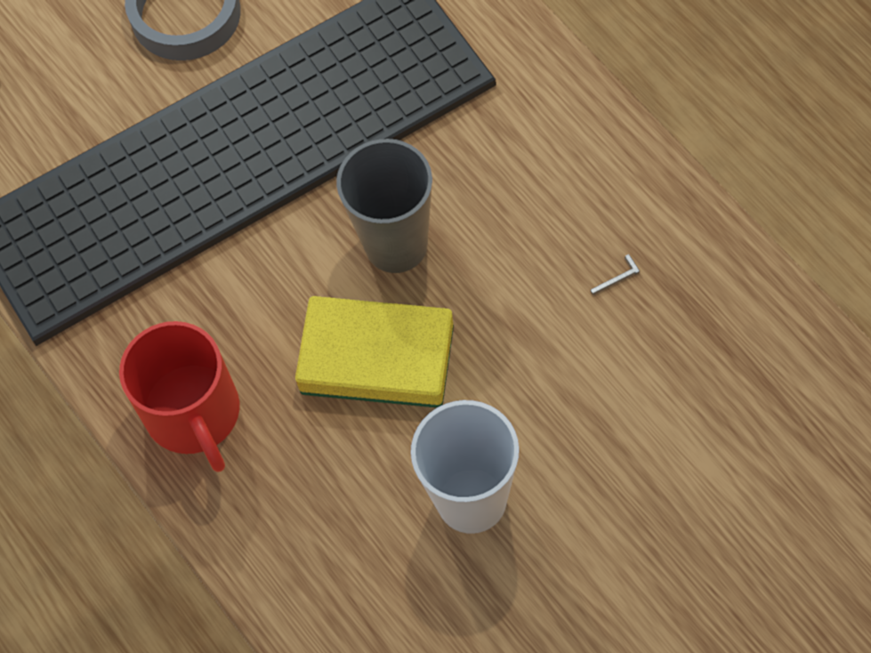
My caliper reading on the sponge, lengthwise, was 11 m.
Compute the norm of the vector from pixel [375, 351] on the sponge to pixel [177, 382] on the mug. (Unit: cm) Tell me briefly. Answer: I get 16 cm.
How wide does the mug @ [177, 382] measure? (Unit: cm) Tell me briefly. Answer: Approximately 7 cm.
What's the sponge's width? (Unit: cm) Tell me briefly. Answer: Looks like 8 cm.
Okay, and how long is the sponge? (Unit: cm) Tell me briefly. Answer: 11 m can't be right. It looks like about 11 cm.
